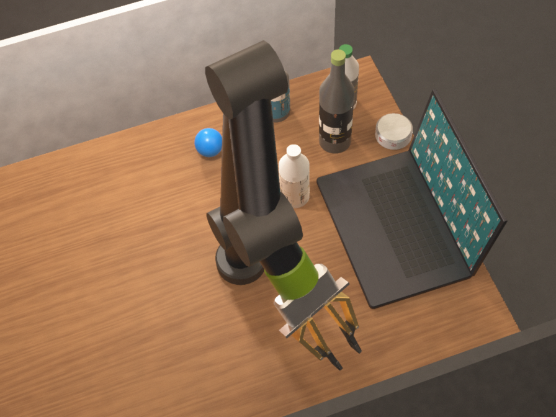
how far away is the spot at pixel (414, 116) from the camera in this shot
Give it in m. about 2.96 meters
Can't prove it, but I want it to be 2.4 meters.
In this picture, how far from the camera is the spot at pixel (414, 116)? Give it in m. about 2.96 meters
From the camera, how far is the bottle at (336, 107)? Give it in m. about 1.97 meters
